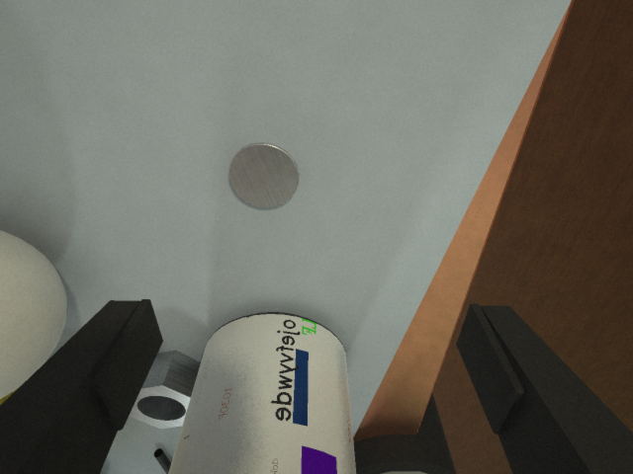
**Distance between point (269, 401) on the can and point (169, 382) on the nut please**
~7.1 centimeters.

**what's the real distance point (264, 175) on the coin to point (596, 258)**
~163.3 centimeters.

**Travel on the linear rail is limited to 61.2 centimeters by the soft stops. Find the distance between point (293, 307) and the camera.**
~17 centimeters.

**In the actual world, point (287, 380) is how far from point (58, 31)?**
~13.7 centimeters.

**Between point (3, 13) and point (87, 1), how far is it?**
~2.5 centimeters.

